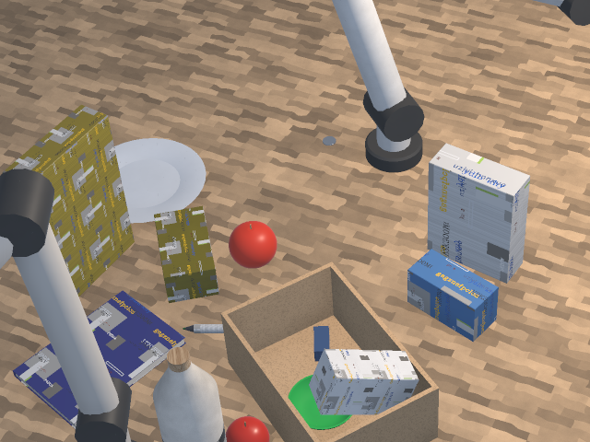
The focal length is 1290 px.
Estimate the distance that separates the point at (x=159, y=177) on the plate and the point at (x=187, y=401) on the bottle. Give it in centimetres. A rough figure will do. 77 centimetres
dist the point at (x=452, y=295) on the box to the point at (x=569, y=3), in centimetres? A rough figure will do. 53 centimetres
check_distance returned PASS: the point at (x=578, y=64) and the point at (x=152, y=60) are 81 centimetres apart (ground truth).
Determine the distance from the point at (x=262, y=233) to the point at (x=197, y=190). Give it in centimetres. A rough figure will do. 21 centimetres
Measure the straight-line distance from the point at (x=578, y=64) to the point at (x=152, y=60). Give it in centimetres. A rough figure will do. 81 centimetres
